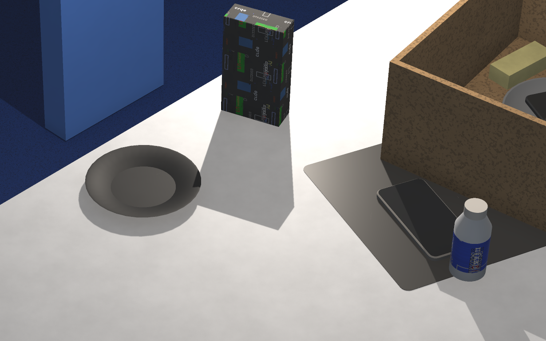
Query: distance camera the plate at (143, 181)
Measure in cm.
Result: 260 centimetres.
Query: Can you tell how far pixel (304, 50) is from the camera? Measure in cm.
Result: 288 centimetres.
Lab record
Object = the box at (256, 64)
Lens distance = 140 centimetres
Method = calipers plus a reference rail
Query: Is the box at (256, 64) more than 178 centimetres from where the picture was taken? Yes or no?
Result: No.
